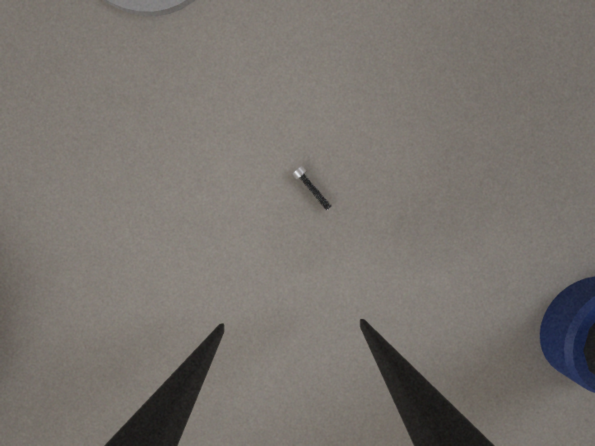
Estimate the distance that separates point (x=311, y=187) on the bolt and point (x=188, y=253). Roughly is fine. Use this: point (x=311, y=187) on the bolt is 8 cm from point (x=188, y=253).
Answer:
8 cm
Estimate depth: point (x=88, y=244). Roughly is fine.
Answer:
13 cm
